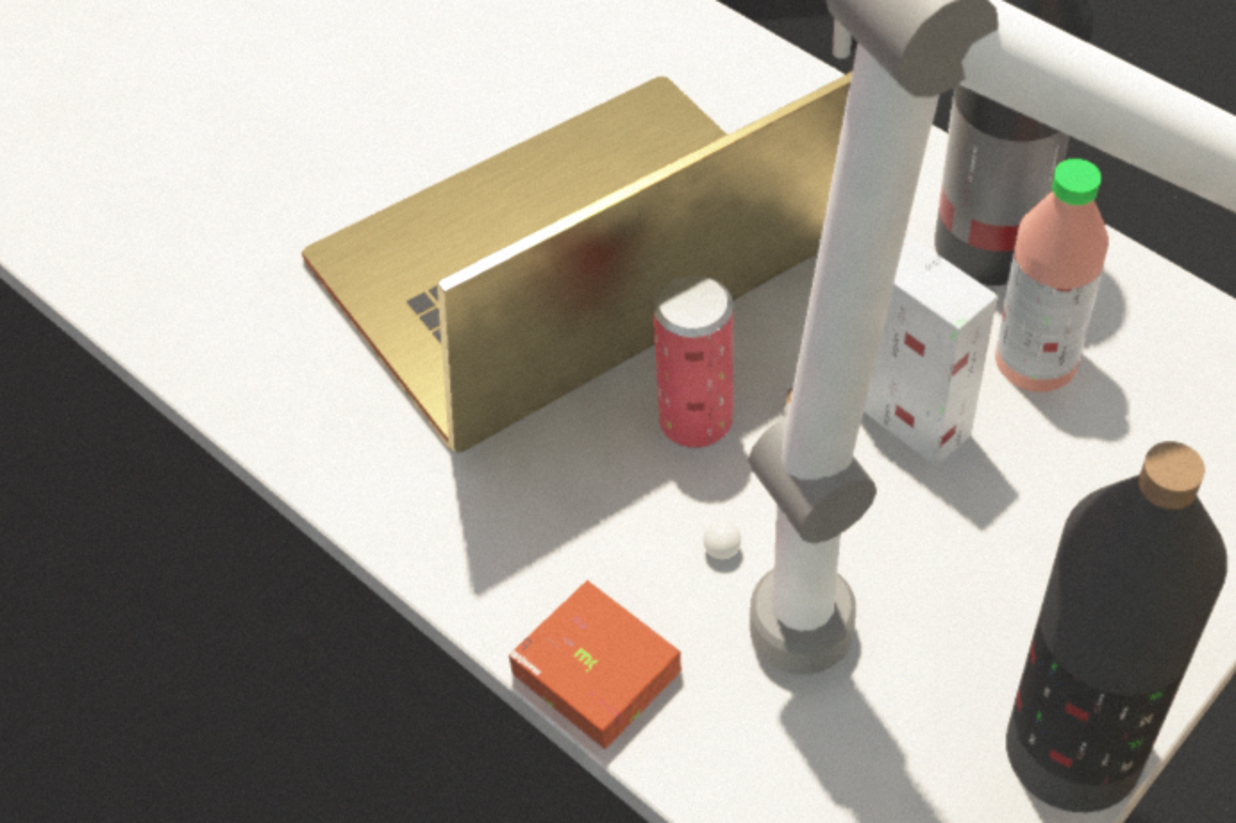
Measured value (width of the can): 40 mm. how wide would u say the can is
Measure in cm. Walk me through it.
Physical size ~ 4.0 cm (your figure)
There's nothing to calculate: the width is 4.0 cm.
